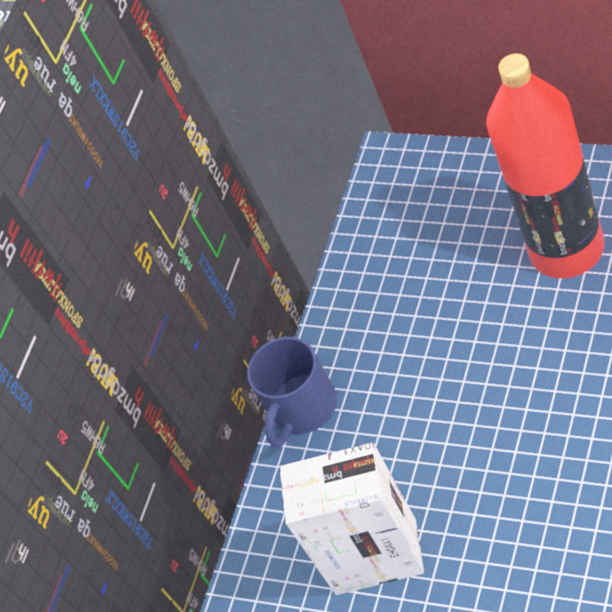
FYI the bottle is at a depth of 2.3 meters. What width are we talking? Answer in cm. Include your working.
Distance = 230.0 cm, as given
Endpoints: (503, 177), (581, 153)
Size in the image = √((581 − 503)² + (177 − 153)²) = 82 px
Focal length ≈ 1650 px
Real size = distance × size in the image ÷ focal length = 230.0 × 82 ÷ 1650 = 11.4 cm
